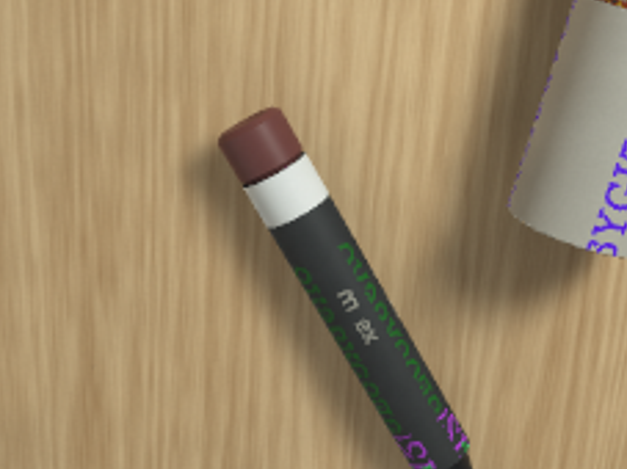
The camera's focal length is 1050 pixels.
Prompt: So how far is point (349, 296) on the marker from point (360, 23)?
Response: 4.7 centimetres

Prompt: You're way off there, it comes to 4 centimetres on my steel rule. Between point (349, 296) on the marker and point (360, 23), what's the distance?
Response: 4 centimetres

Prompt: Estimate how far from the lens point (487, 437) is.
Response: 17.4 centimetres

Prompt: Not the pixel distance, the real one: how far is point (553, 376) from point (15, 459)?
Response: 9.1 centimetres

